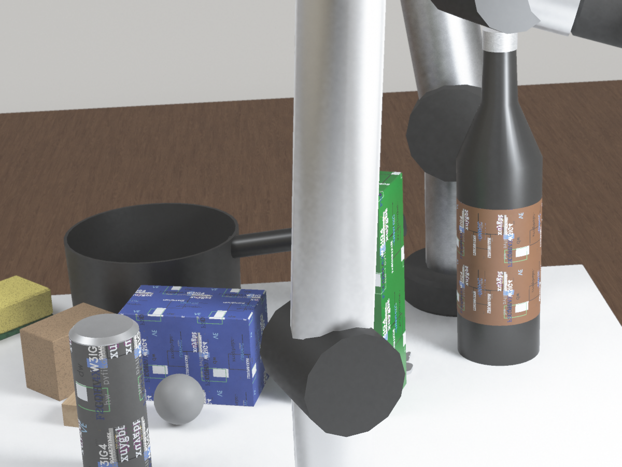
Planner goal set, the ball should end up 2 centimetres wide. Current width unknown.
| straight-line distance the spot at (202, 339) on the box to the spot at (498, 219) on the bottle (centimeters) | 28 |
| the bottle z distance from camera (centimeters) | 122 |
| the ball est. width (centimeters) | 4 |
